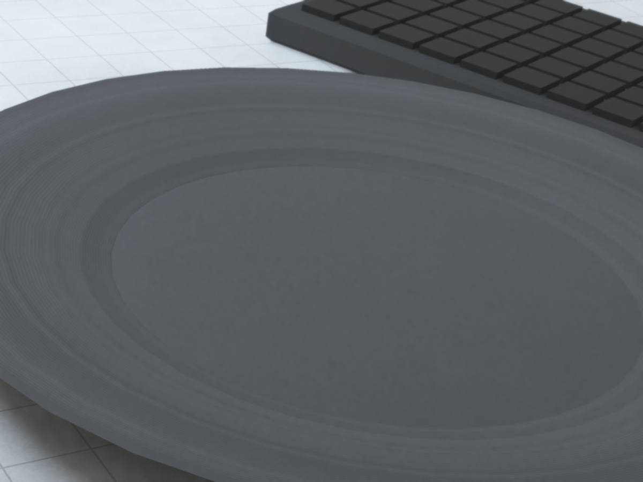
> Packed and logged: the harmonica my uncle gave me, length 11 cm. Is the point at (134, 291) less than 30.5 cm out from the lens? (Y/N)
N
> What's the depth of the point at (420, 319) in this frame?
42.6 cm
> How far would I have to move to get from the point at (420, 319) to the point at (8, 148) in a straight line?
13.8 cm
